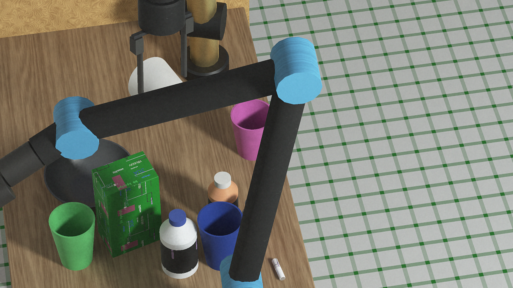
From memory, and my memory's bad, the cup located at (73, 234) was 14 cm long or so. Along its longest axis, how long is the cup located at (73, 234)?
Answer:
Approximately 12 cm
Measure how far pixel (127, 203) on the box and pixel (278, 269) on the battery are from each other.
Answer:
Approximately 29 cm
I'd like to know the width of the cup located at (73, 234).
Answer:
Approximately 7 cm
